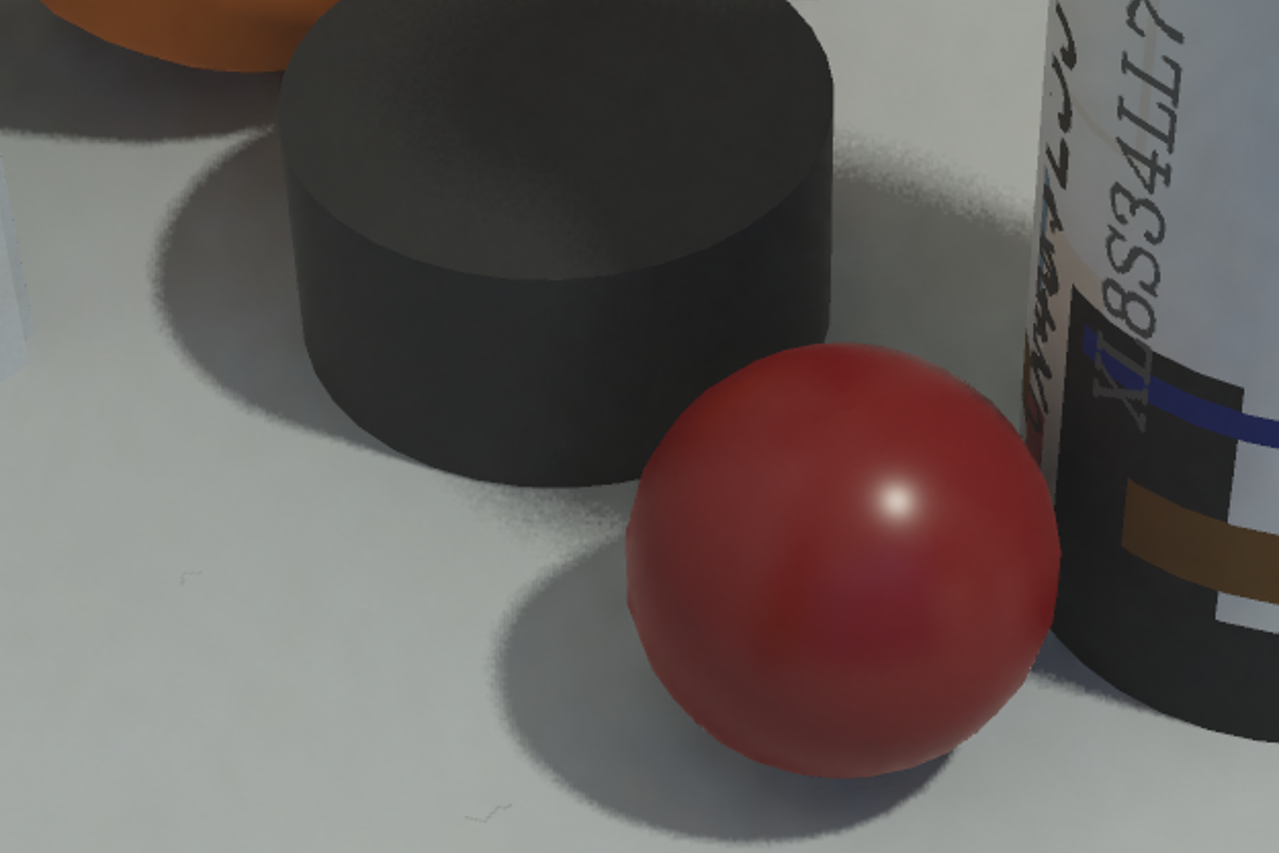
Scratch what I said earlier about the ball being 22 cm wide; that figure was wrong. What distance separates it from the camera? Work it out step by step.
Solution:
Physical span ~ 3.8 cm
Edges: (628, 573), (1059, 546)
Apparent span = sqrt((1059 - 628)**2 + (573 - 546)**2) = 432 px
Focal length ~ 3750 px
Distance from the camera = focal length * physical span / apparent span = 3750 * 3.8 / 432 = 33.0 cm
